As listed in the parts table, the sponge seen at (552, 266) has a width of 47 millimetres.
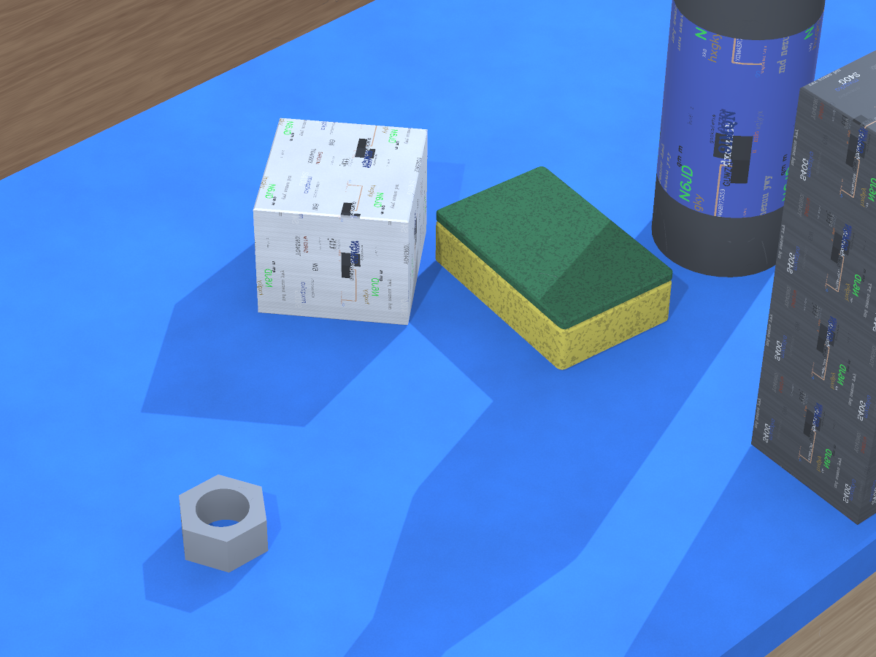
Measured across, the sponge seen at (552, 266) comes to 47 millimetres.
